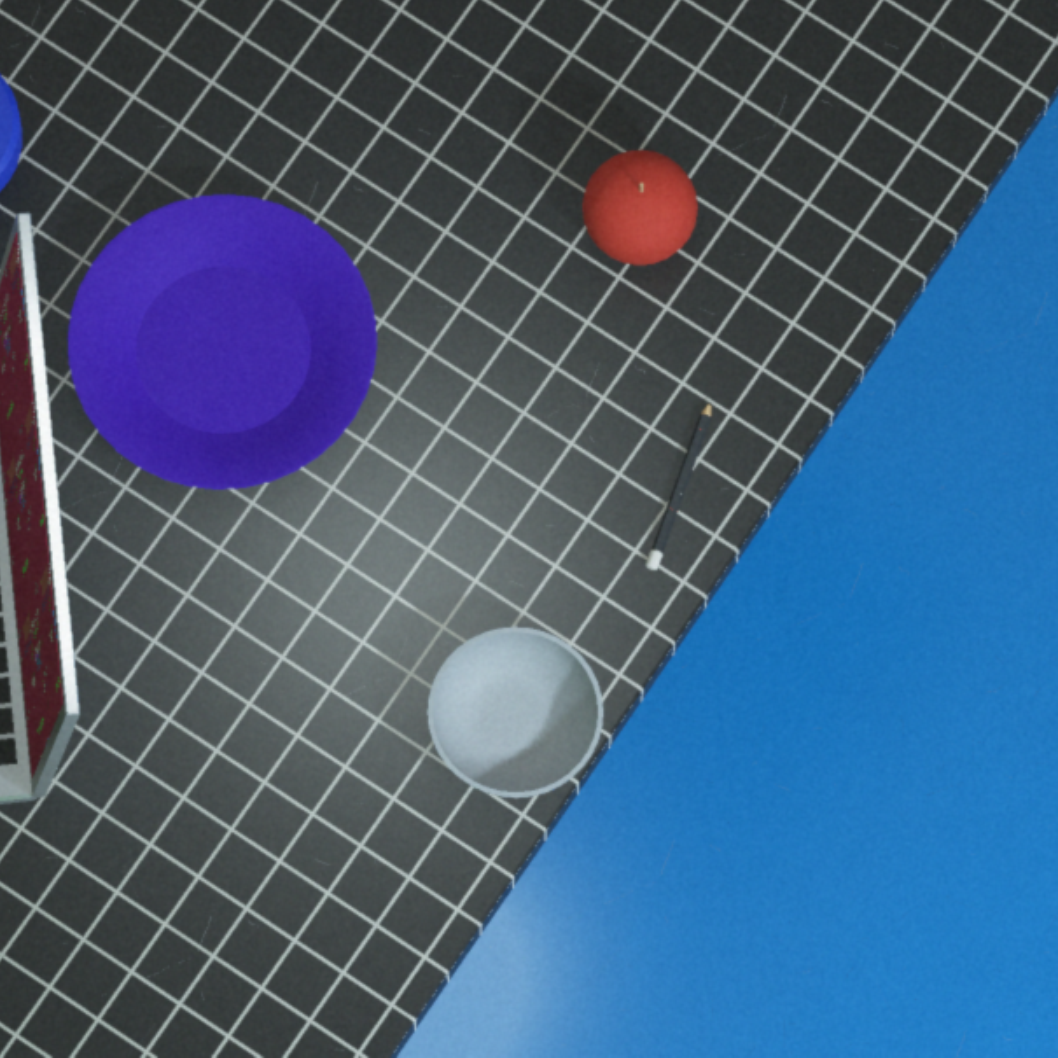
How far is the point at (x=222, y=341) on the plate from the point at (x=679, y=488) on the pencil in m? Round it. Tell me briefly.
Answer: Around 0.3m, point to point.
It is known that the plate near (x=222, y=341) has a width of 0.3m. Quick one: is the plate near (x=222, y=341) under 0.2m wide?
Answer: no
